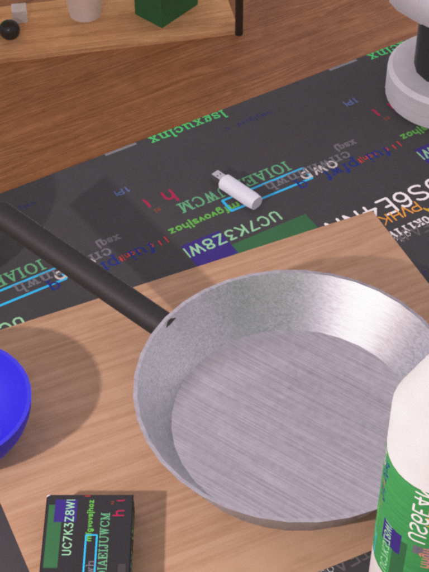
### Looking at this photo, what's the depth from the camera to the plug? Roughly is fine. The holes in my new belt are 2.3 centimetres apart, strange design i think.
125 centimetres

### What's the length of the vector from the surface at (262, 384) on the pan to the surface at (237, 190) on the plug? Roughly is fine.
21 centimetres

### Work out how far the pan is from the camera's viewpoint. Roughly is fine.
111 centimetres

